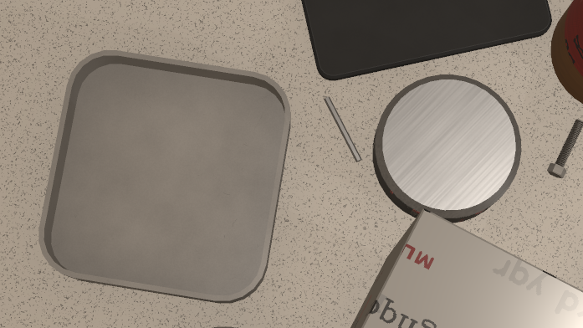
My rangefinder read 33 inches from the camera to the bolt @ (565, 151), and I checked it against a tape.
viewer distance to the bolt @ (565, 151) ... 33 inches
